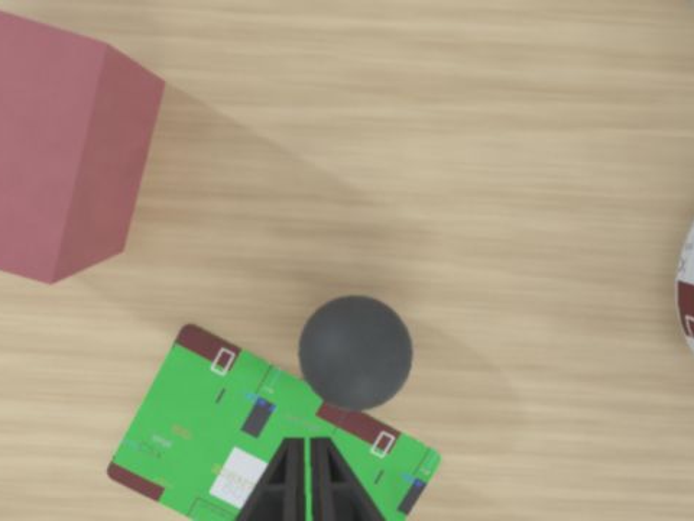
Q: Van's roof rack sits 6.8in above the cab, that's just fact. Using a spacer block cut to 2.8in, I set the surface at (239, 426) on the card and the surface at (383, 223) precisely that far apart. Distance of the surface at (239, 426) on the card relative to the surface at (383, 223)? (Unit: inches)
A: 2.8in
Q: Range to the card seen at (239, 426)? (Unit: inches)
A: 6.5in
